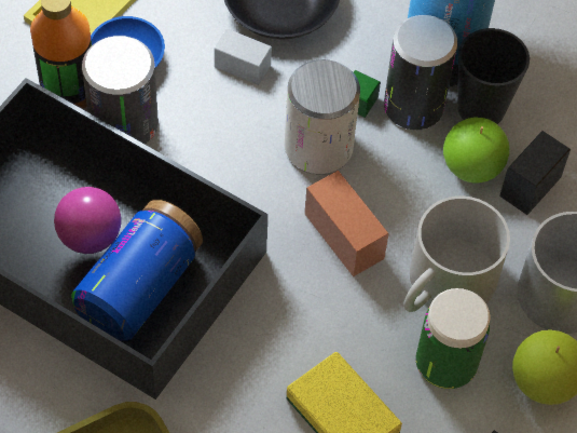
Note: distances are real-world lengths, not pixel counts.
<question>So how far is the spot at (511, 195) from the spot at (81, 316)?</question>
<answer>Roughly 46 cm.</answer>
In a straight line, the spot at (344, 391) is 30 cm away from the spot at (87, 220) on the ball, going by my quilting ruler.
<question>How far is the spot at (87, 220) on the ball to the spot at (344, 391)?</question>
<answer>It's 30 cm, as stated.</answer>
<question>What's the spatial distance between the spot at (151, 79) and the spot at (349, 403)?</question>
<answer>Straight line: 39 cm.</answer>
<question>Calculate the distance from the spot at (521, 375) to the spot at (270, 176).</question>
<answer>35 cm</answer>
